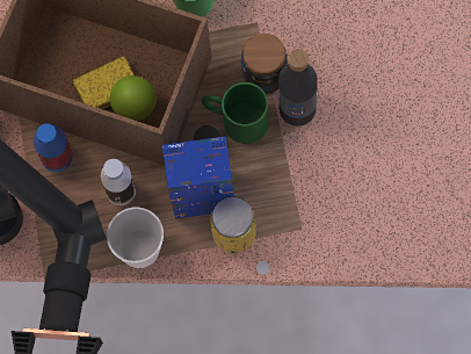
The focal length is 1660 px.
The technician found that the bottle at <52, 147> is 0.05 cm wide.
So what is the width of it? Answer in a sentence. 0.05 cm can't be right. It looks like about 0.05 m.
